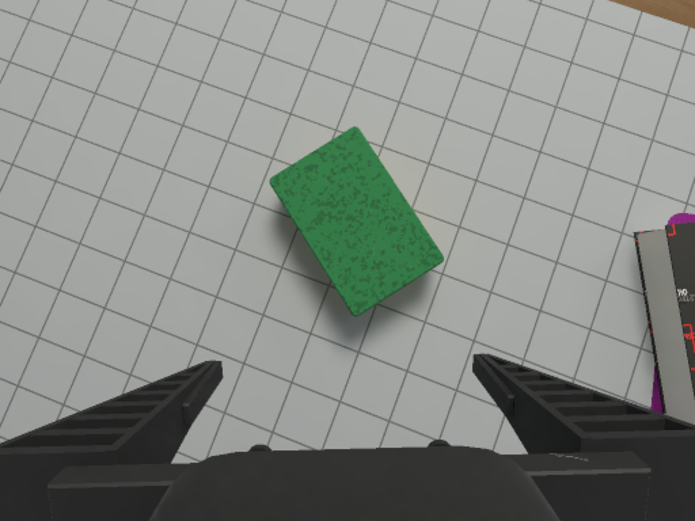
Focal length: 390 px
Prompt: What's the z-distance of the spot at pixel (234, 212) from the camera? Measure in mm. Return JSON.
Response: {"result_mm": 275}

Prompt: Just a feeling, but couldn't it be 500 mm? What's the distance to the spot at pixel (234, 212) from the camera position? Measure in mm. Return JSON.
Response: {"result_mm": 275}

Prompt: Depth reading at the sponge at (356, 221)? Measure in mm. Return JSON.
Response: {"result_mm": 238}

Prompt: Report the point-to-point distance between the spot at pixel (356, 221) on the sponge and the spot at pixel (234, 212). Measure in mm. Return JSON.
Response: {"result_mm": 95}

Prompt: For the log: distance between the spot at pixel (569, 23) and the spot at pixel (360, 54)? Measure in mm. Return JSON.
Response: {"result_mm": 154}

